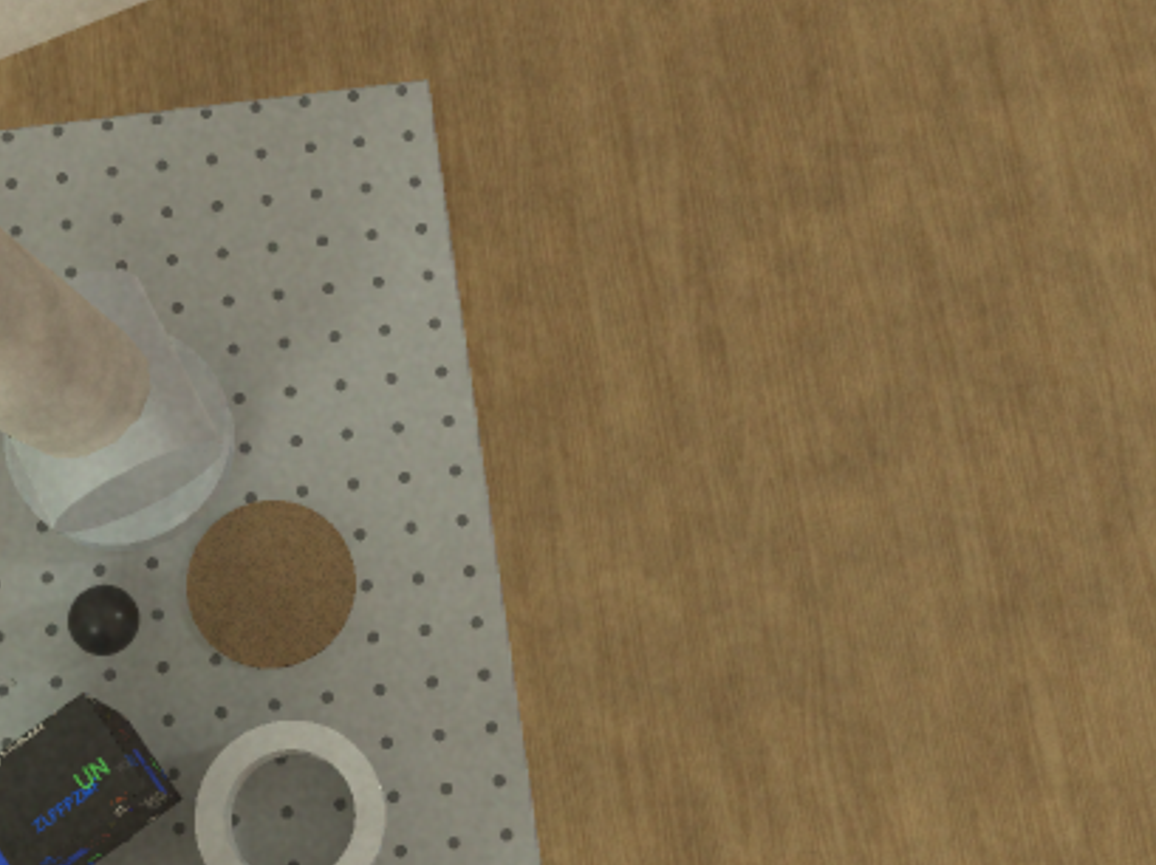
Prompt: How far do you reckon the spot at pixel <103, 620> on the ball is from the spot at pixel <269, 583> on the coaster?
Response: Approximately 106 millimeters.

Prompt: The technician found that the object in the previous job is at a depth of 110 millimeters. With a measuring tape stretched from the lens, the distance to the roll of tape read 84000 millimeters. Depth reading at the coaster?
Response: 1270 millimeters from the camera.

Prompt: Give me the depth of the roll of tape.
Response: 84000 millimeters can't be right. It looks like about 1193 millimeters.

